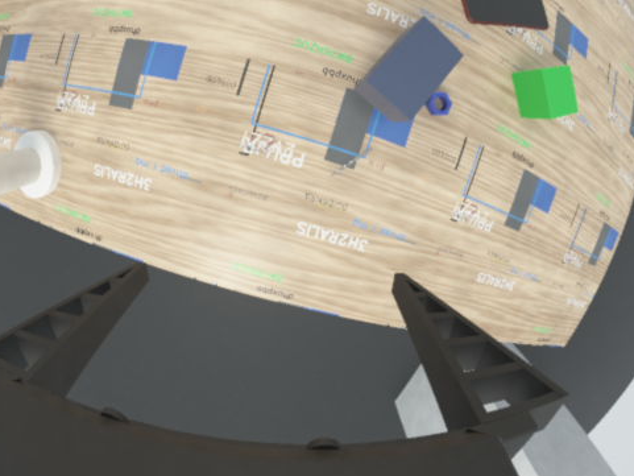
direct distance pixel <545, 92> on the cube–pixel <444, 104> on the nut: 126 mm
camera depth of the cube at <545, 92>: 250 mm
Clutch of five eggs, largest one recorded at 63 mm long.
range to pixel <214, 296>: 1067 mm
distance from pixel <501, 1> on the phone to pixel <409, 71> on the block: 207 mm
